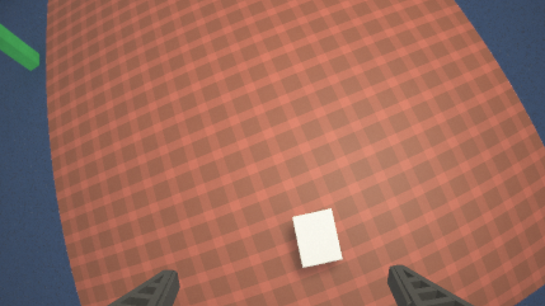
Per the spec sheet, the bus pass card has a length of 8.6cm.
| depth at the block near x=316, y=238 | 29cm. |
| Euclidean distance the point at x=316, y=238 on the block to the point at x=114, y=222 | 23.2cm. |
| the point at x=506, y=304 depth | 28.3cm. |
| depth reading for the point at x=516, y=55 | 124.3cm. |
